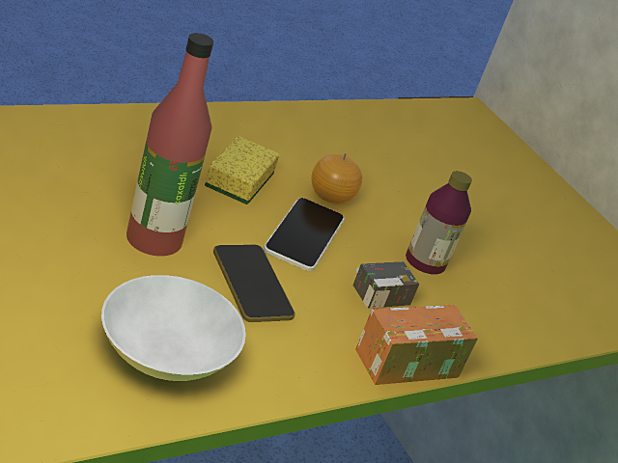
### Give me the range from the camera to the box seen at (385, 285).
~1.38 meters

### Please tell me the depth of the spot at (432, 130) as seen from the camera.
~1.86 meters

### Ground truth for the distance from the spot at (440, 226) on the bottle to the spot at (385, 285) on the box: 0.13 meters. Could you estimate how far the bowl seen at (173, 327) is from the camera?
~1.2 meters

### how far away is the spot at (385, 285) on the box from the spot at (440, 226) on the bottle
0.13 meters

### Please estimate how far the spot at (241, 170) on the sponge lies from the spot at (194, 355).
~0.36 meters

